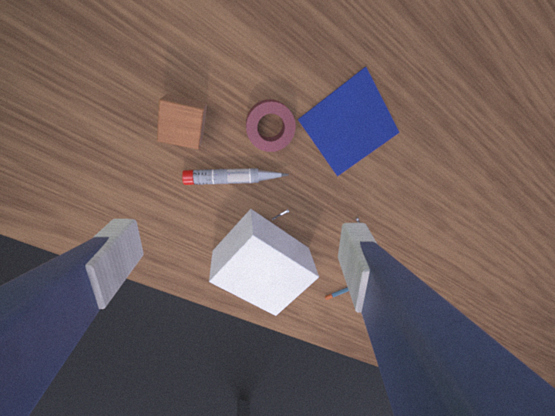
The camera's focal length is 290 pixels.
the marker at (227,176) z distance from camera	353 mm.
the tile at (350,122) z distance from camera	355 mm.
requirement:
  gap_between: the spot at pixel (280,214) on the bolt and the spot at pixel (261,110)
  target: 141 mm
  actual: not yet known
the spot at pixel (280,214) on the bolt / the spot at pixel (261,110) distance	148 mm.
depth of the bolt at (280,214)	406 mm.
